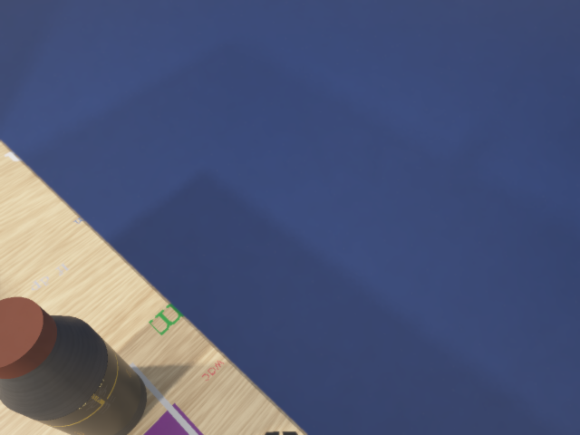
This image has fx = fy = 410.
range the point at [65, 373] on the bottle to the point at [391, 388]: 1080 mm
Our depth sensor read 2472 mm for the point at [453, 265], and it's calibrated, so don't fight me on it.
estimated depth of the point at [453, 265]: 2472 mm
